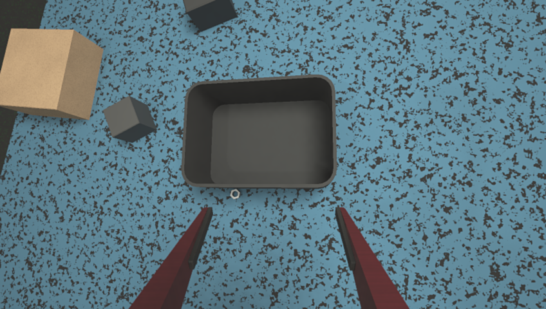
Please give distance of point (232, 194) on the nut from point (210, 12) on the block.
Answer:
About 20.3 cm, straight-line.
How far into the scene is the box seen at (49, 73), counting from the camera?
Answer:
Somewhere near 31.6 cm.
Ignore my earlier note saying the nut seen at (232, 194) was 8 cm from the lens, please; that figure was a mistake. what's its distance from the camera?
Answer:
That's 30.6 cm.
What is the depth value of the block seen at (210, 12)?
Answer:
About 31.5 cm.
